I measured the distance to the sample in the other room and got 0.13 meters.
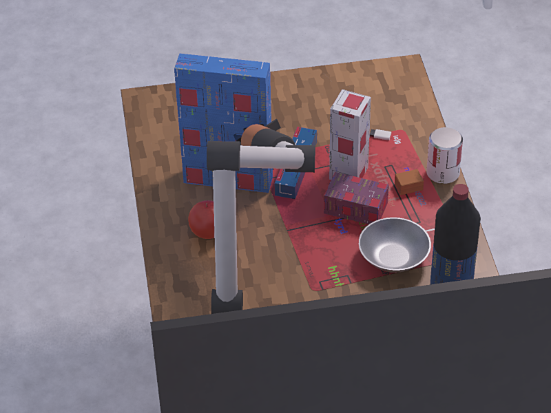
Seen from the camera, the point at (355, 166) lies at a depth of 3.32 meters.
